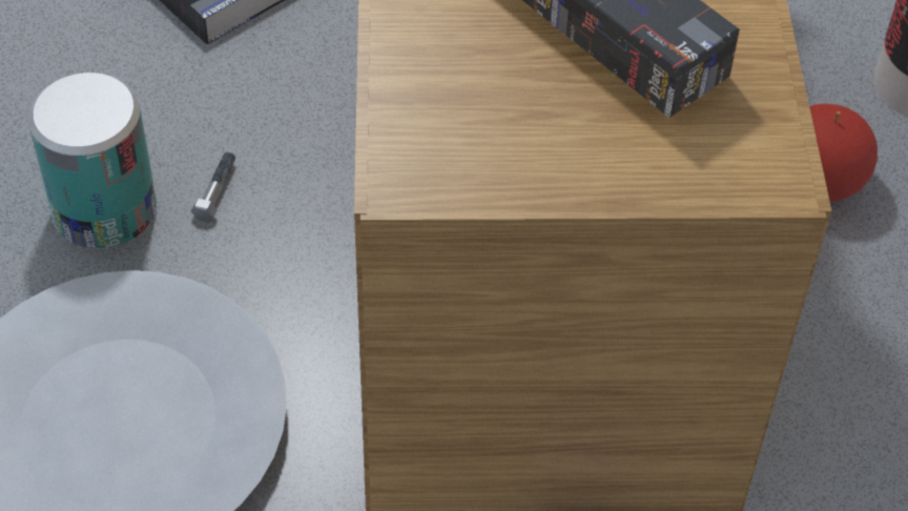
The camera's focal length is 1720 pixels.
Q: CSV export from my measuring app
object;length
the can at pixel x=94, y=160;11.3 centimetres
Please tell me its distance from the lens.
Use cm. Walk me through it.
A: Actual size = 11.3 cm (from the question)
Opposite edges: (74, 75), (117, 245)
Size in pixels = sqrt((117 - 74)^2 + (245 - 75)^2) = 175 px
Depth = focal length * actual size / size in pixels = 1720 * 11.3 / 175 = 111.1 cm
